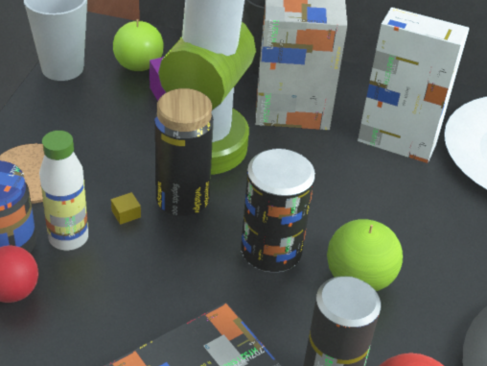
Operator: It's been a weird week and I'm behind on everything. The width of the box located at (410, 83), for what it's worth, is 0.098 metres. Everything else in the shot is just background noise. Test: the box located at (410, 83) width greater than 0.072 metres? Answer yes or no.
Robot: Yes
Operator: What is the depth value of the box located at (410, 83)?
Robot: 1.057 metres
